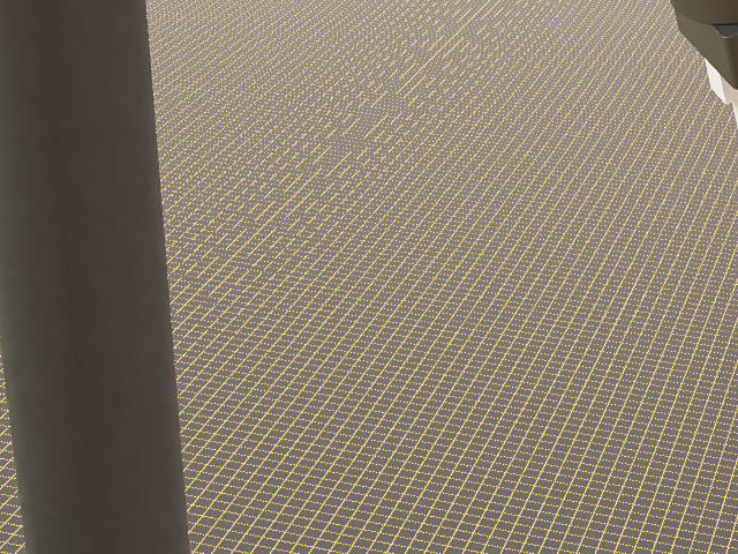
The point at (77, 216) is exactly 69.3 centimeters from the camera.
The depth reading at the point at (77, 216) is 69.3 centimeters.
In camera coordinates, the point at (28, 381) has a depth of 72.8 centimeters.
